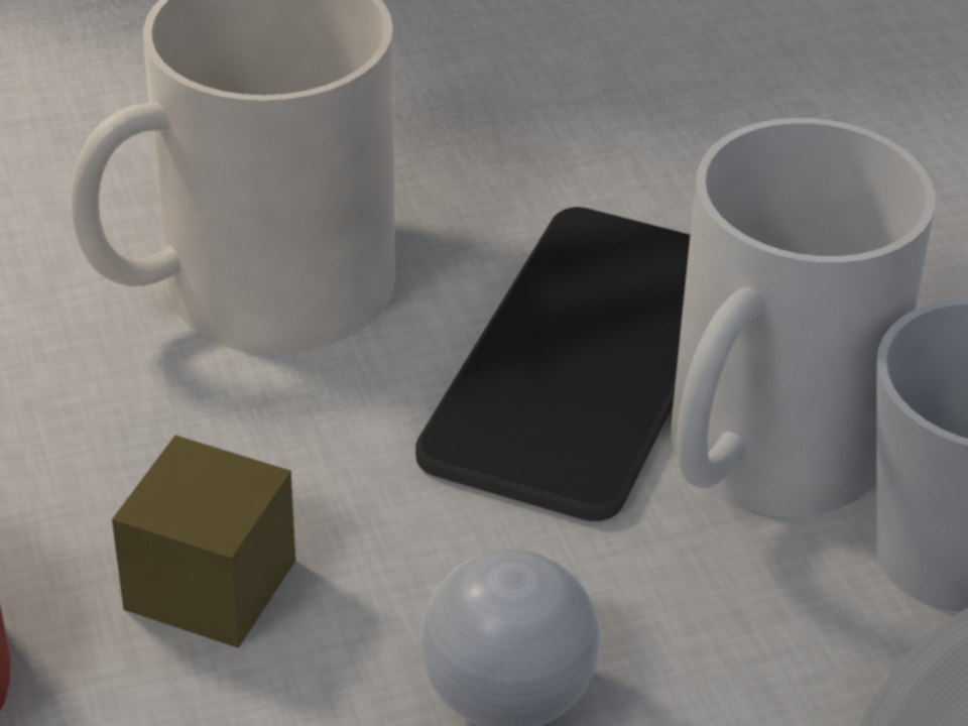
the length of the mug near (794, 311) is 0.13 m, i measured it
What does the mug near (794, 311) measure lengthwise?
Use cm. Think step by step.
Real size ≈ 13.0 cm (given)
So the length is 13.0 cm.
